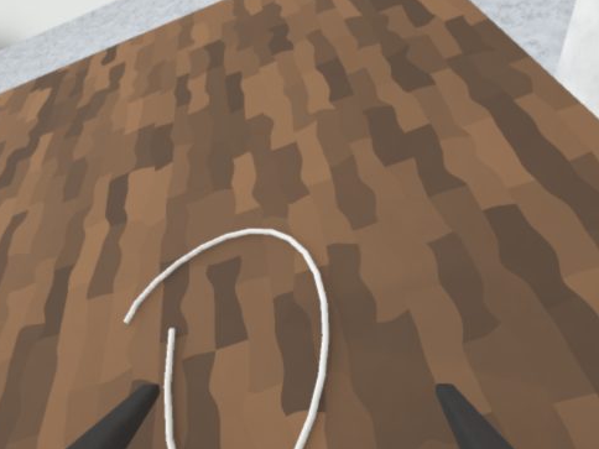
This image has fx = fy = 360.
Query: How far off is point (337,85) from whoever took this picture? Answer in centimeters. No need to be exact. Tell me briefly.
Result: About 30 cm.
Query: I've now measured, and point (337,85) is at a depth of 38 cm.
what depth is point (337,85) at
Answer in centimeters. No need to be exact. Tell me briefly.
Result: Based on your figure, 38 cm.
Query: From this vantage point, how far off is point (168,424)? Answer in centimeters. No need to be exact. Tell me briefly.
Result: The depth is 22 cm.
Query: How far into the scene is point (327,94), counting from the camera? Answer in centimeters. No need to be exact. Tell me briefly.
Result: Depth: 38 cm.
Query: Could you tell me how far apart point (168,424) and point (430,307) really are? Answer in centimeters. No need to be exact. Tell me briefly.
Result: I get 18 cm.
